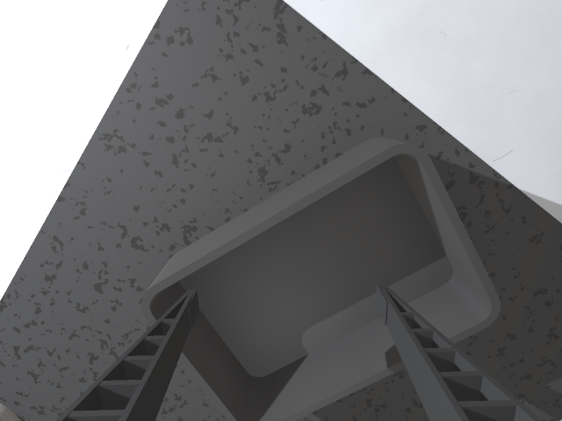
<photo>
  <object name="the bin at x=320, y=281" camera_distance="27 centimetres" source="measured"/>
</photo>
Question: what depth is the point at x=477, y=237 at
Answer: 26.3 centimetres

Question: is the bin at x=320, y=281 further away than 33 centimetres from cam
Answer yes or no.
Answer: no

